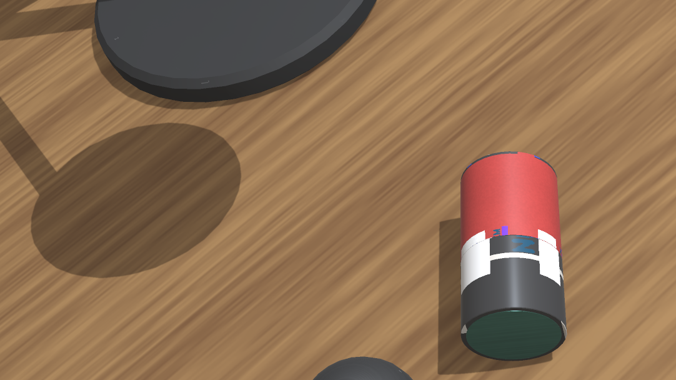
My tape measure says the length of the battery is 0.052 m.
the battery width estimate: 0.024 m
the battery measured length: 0.052 m
